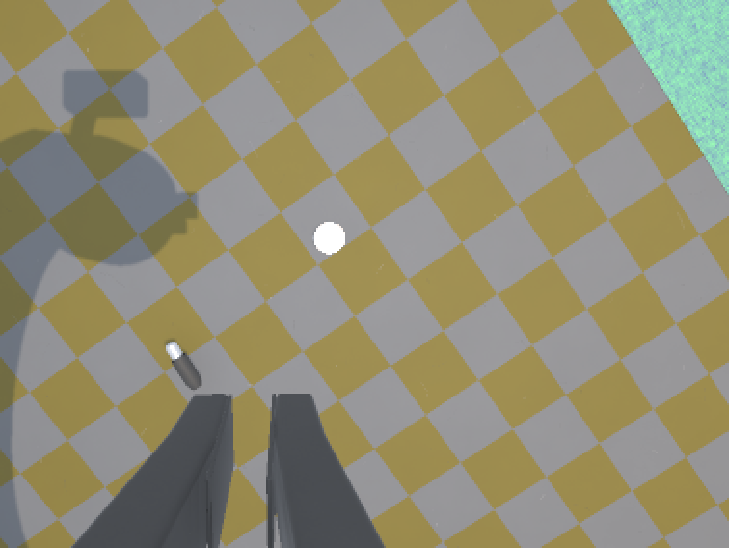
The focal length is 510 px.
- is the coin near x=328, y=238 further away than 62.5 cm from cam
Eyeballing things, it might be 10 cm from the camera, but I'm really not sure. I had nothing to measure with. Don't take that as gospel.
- No.
